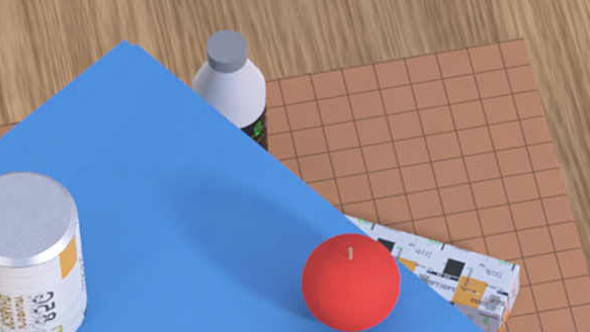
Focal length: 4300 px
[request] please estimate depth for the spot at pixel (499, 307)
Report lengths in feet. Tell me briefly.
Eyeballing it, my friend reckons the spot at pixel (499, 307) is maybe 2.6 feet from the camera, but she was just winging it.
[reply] It's roughly 10.5 feet from the lens.
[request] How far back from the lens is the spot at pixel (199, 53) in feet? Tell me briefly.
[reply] Roughly 14.3 feet.
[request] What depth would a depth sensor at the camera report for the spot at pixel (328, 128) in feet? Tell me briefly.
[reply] 10.9 feet.
